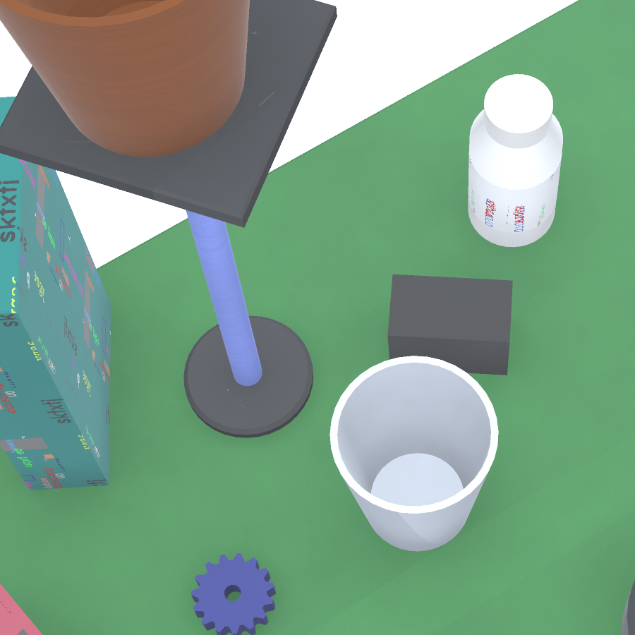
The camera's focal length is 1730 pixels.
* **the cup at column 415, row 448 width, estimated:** 6.7 centimetres
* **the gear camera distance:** 75.1 centimetres
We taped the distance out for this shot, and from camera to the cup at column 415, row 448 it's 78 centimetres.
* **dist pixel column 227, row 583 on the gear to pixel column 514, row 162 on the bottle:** 22.3 centimetres
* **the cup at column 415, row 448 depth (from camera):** 78 centimetres
